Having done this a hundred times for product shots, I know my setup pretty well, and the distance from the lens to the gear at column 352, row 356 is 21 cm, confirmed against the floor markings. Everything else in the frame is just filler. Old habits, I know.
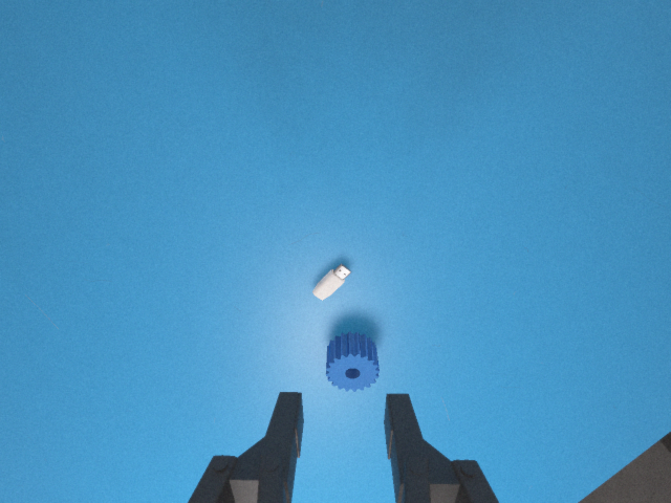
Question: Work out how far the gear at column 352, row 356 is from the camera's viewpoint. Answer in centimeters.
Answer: 21 cm

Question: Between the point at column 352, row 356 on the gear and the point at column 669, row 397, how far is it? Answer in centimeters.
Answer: ~24 cm

